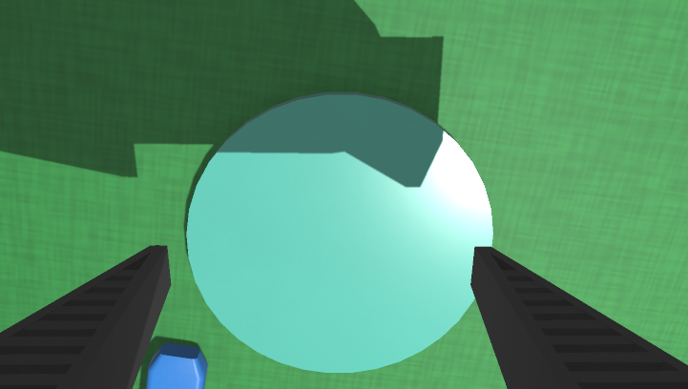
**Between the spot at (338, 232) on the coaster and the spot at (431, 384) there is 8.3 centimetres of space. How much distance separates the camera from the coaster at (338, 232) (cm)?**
The camera is 23.6 centimetres from the coaster at (338, 232).

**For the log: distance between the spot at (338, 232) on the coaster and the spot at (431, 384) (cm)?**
It comes to 8.3 centimetres.

